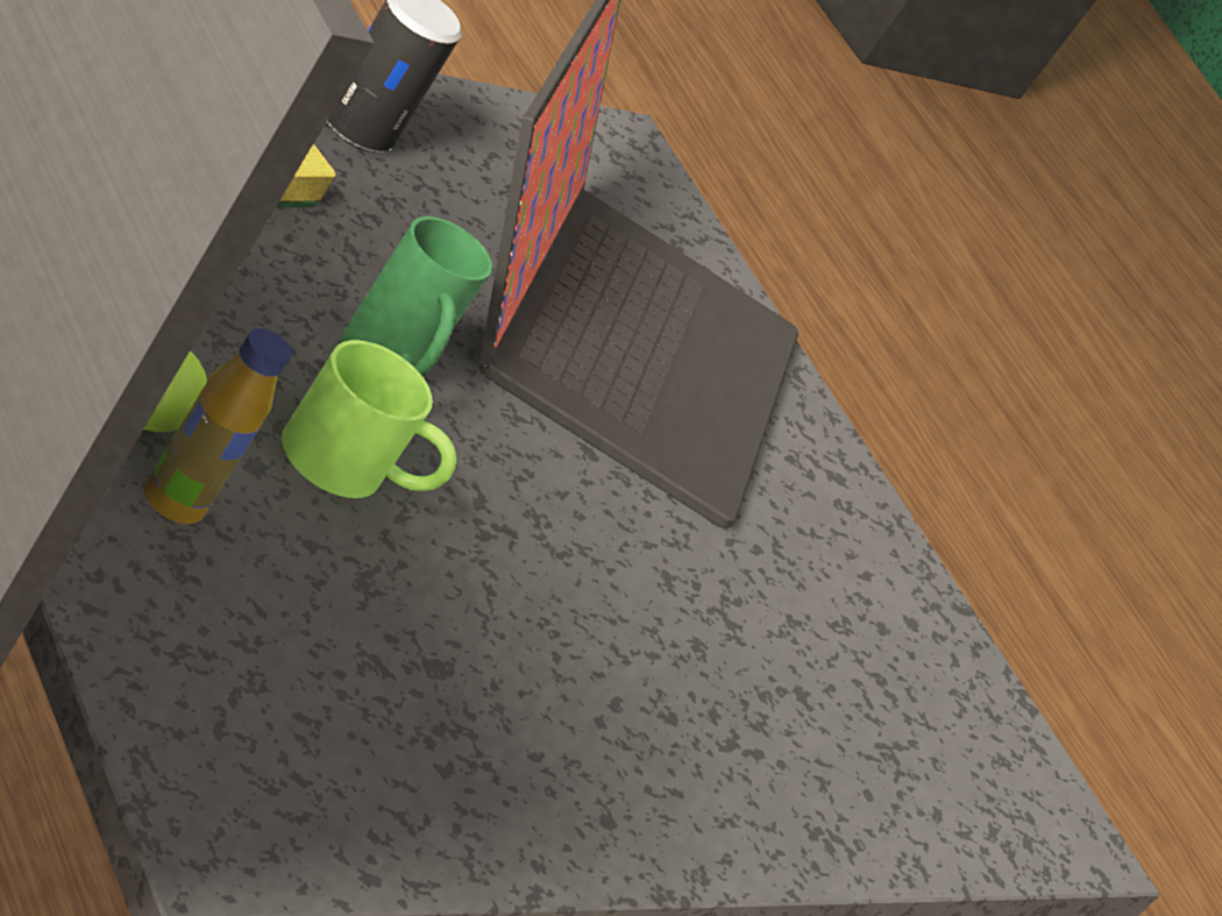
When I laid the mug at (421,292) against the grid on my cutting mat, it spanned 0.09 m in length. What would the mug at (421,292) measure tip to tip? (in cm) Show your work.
Real span = 9.0 cm (from the question)
No estimate is needed, so the answer is 9.0 cm.
